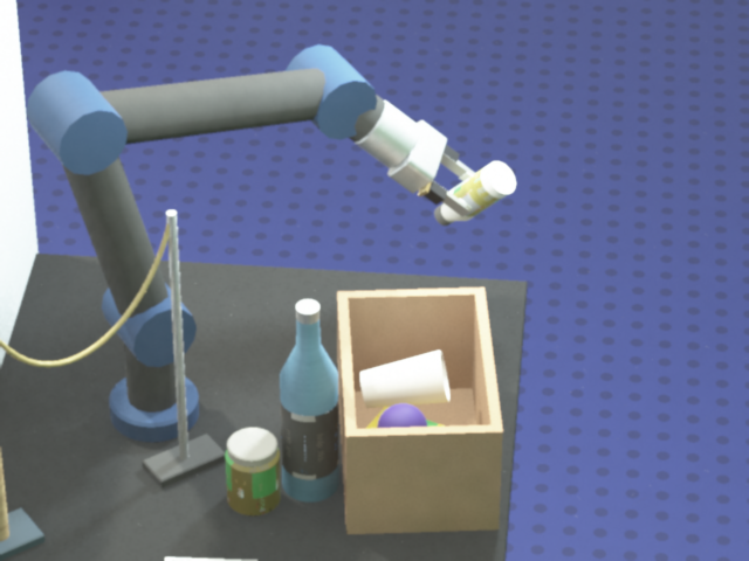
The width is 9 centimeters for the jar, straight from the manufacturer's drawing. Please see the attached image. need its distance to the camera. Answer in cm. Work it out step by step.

Actual size ~ 9.0 cm (given)
Edges: (226, 472), (279, 472)
Apparent size = 279 - 226 = 53 px
Focal length ~ 2830 px
Depth = focal length * actual size / apparent size = 2830 * 9.0 / 53 = 480.6 cm
